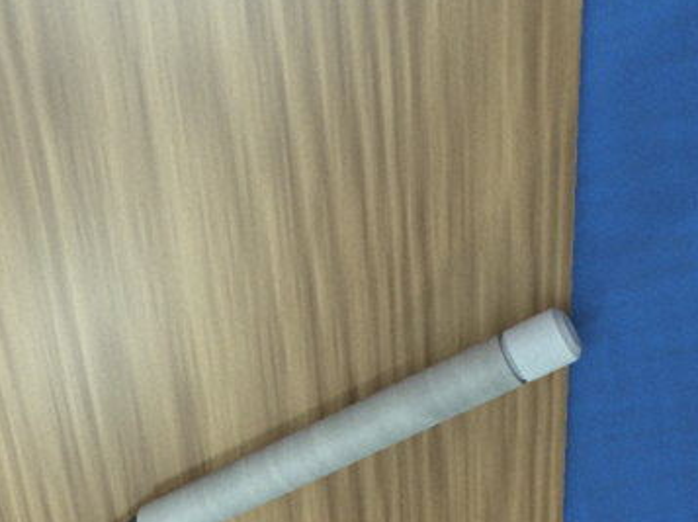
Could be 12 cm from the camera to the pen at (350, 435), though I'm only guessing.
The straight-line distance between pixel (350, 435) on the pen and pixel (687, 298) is 5.1 cm.
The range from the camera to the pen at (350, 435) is 15 cm.
